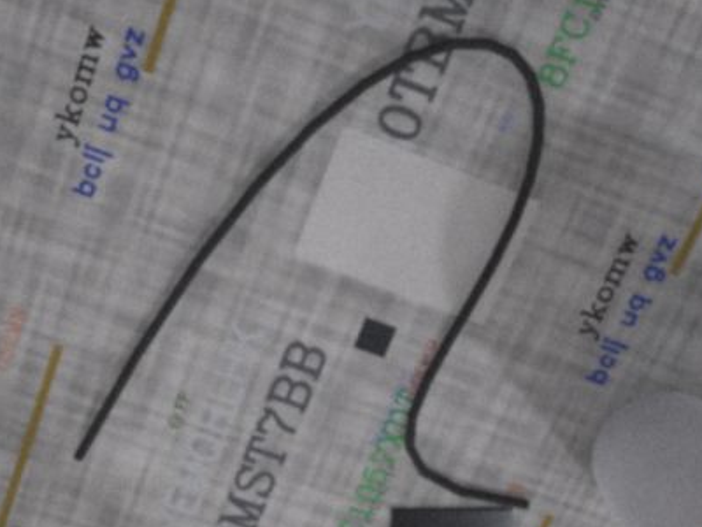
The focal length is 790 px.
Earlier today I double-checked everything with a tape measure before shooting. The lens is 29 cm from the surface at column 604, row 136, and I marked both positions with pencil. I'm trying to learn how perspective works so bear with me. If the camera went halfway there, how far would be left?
That comes to 14.5 cm.
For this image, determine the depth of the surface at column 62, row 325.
It's 28.4 cm away.
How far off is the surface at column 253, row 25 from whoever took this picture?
The depth is 27 cm.
